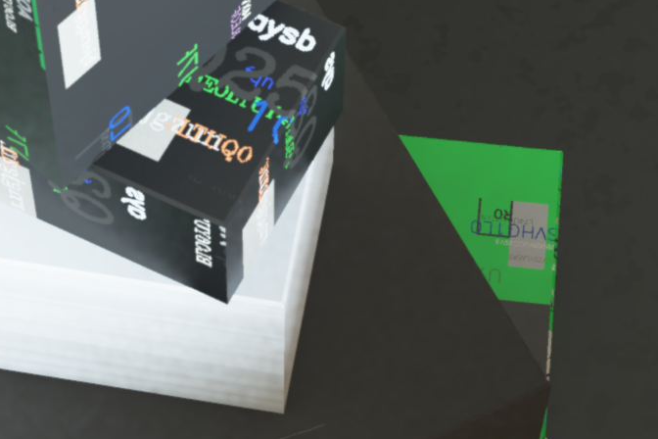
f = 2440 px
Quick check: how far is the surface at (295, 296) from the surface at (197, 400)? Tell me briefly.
Looks like 4 cm.

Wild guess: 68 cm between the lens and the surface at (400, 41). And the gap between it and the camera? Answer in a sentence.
I'd say 72.9 cm.

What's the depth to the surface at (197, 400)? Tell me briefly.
Approximately 56.8 cm.

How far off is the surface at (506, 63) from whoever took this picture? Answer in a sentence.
I'd say 72.6 cm.

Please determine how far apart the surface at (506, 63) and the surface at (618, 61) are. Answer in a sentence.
It's about 3.3 cm.

